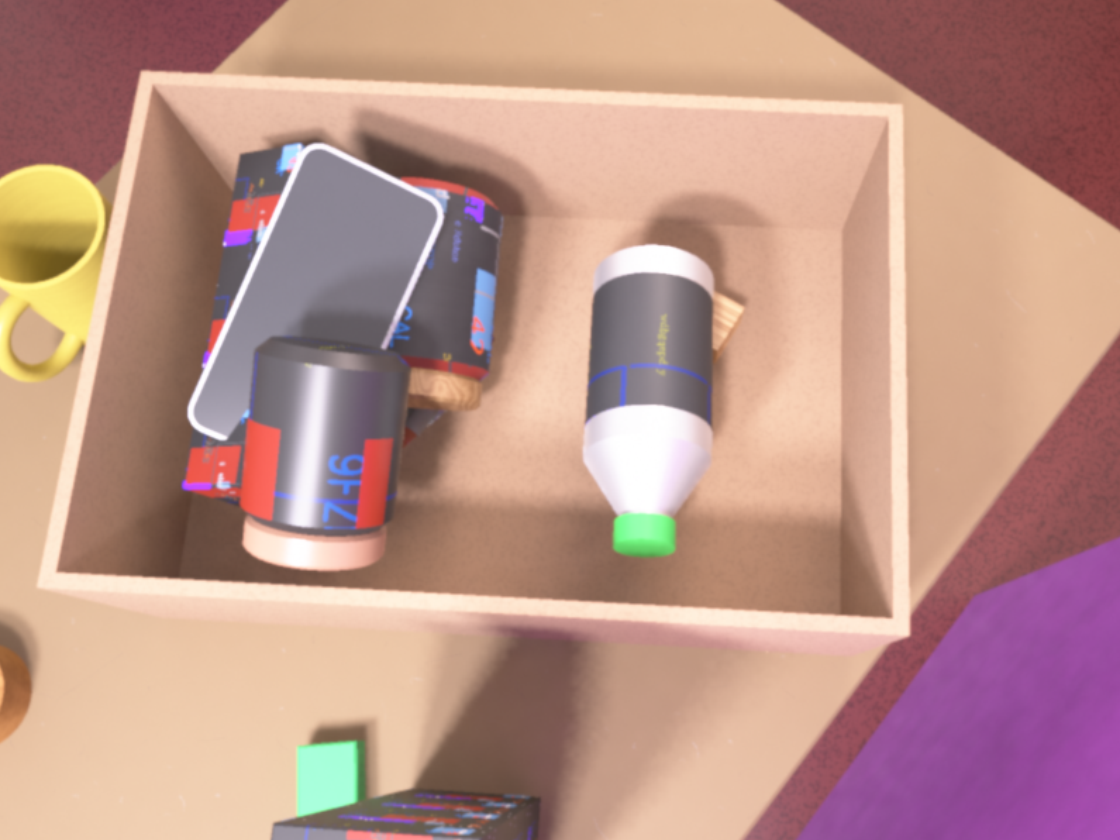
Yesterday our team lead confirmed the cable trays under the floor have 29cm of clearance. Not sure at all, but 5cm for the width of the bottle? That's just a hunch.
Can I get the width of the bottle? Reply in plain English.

The physical width of the bottle comes out to 6.2cm.

